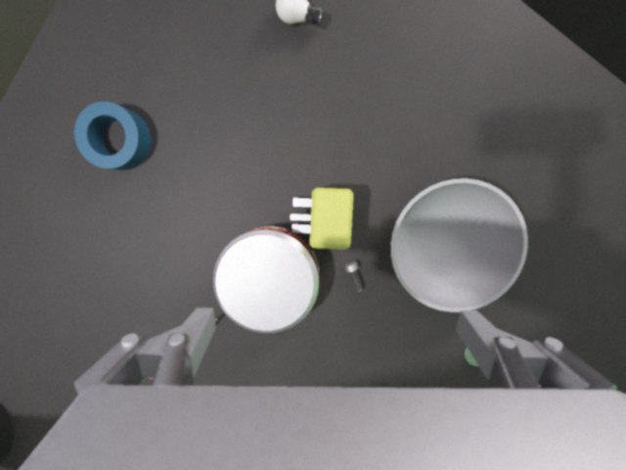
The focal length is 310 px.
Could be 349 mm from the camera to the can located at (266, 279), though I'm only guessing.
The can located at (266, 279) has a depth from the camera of 246 mm.
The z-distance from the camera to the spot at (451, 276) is 271 mm.
